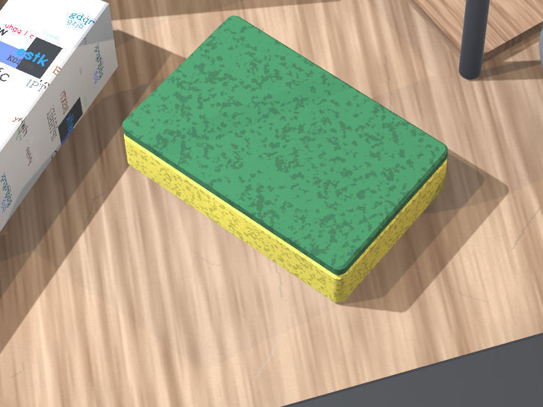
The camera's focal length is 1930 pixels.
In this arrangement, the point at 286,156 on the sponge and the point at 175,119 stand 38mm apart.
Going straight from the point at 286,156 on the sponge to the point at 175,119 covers 38mm.
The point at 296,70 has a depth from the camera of 622mm.
